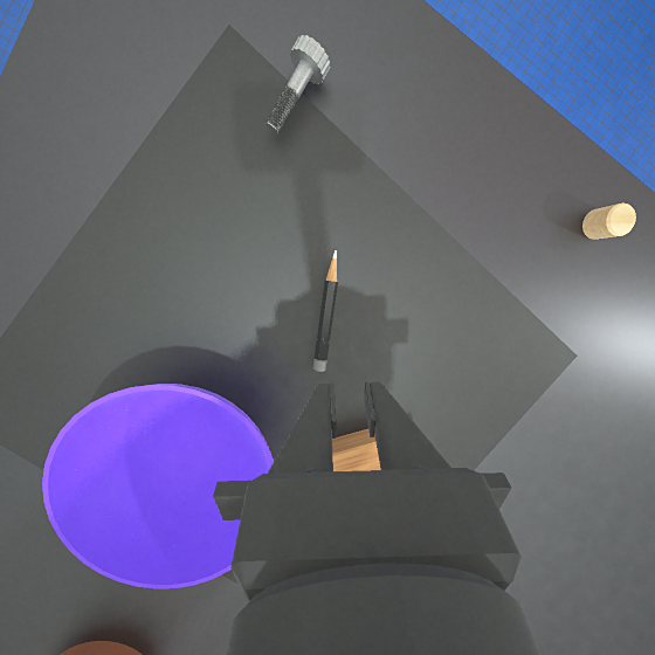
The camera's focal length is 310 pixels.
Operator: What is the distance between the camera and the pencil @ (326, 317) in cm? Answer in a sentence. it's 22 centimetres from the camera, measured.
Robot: Measured from the camera, the pencil @ (326, 317) is 22 centimetres away.
